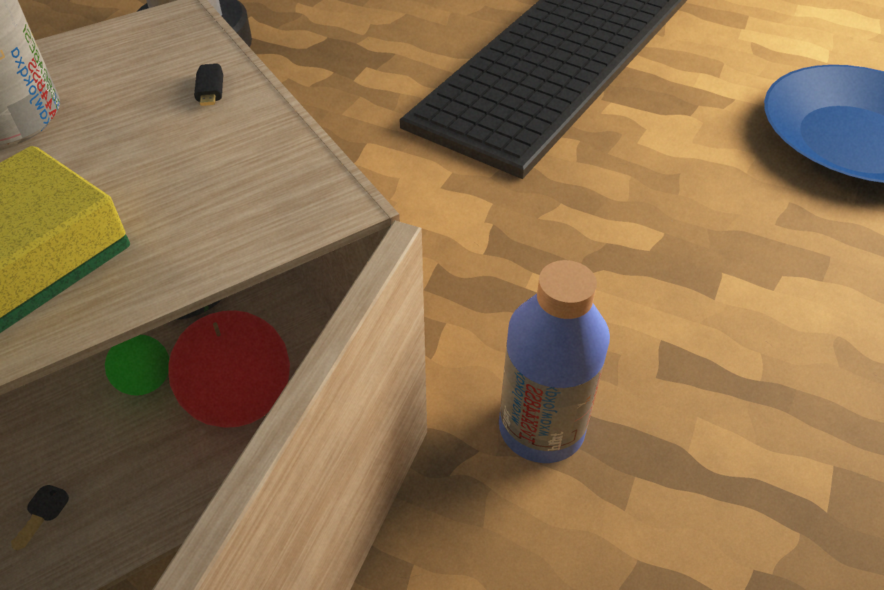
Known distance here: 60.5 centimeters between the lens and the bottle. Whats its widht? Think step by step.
Depth ≈ 60.5 cm (your figure)
Opposite edges: (506, 349), (601, 373)
Size in the image = sqrt((601 - 506)^2 + (373 - 349)^2) = 98 px
Focal length ≈ 780 px
Real size = depth * size in the image / focal length = 60.5 * 98 / 780 = 7.6 cm
